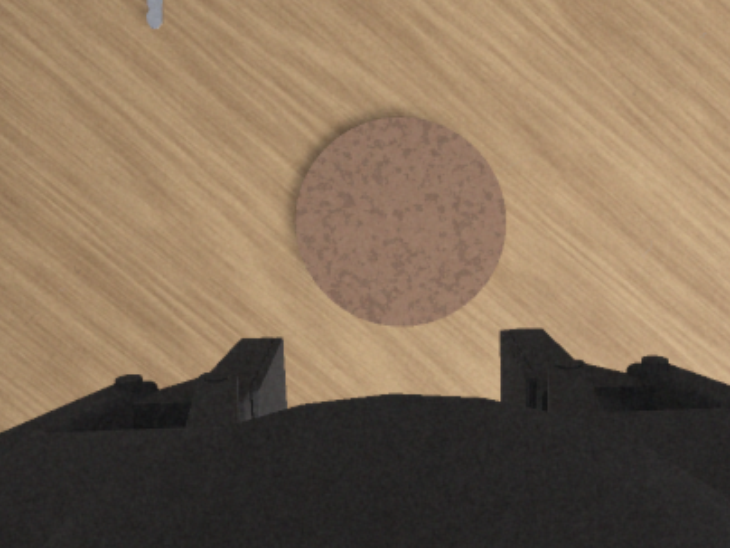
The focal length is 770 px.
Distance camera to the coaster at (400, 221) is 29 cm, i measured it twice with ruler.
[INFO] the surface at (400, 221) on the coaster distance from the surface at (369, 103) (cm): 5
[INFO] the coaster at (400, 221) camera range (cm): 29
